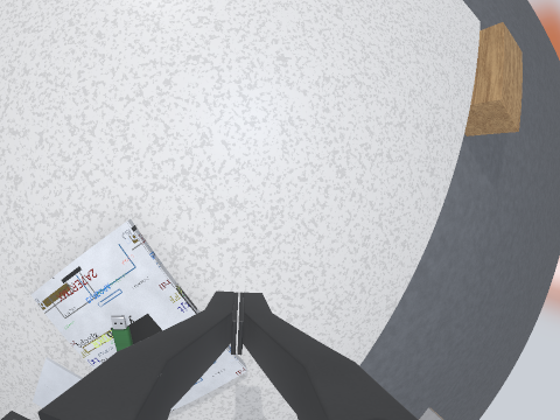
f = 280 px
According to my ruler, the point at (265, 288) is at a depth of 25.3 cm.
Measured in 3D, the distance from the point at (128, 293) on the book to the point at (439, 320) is 189.7 cm.
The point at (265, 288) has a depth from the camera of 25.3 cm.
